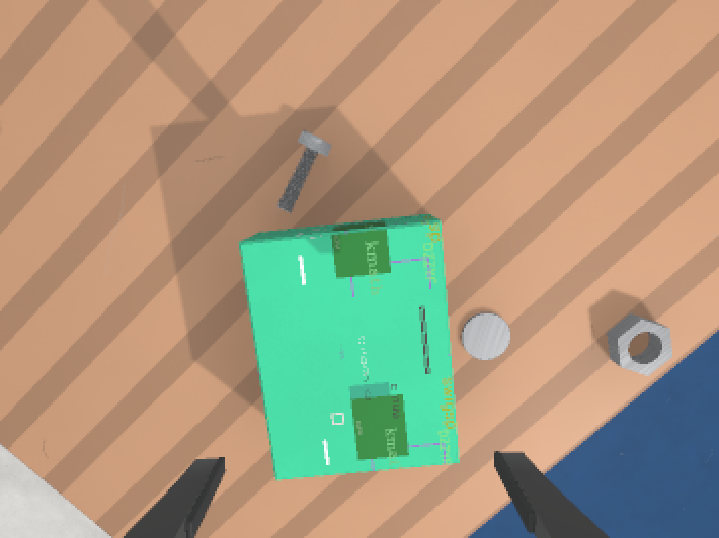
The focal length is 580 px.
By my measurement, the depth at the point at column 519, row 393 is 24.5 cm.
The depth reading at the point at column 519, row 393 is 24.5 cm.
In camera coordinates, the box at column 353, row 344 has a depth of 20.1 cm.
